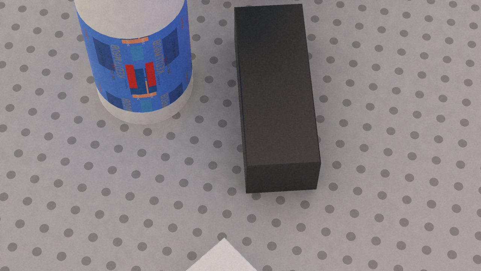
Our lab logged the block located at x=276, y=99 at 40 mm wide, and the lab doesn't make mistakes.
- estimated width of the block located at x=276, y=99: 40 mm.
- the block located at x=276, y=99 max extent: 106 mm.
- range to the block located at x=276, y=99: 503 mm.
